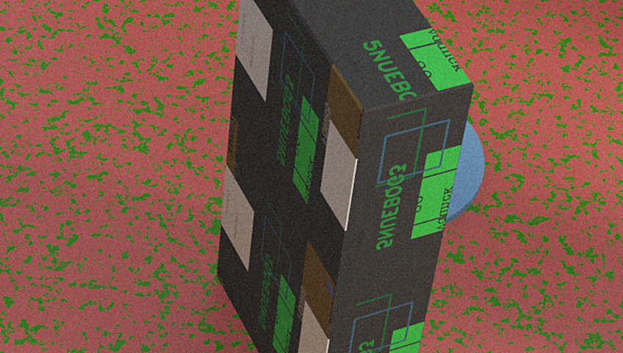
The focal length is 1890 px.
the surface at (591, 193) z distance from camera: 81.2 cm
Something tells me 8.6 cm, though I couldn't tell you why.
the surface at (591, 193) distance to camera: 81.2 cm
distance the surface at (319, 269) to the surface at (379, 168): 6 cm
